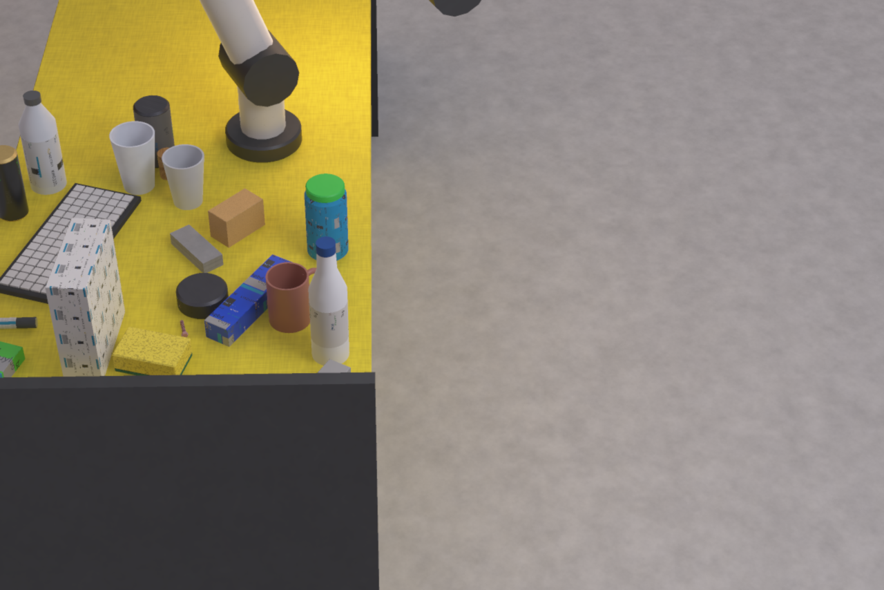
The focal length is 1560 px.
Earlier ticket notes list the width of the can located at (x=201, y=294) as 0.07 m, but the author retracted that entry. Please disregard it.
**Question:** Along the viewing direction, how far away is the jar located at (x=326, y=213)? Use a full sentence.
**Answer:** The scene depth at the jar located at (x=326, y=213) is 2.6 m.

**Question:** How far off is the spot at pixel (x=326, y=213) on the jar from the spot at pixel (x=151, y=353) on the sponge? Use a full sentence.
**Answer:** The direct distance between the spot at pixel (x=151, y=353) on the sponge and the spot at pixel (x=326, y=213) on the jar works out to 0.38 m.

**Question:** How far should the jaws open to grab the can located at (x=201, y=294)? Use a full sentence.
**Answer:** The width of the can located at (x=201, y=294) is 0.09 m.

